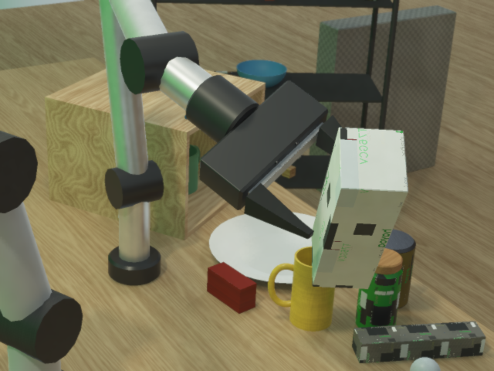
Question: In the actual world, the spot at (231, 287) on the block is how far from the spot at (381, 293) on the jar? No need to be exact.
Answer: Approximately 0.2 metres.

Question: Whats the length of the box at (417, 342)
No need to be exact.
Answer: close to 0.2 metres

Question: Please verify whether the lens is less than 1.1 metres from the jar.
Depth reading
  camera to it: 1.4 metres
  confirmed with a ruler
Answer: no

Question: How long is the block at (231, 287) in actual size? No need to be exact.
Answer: 0.1 metres.

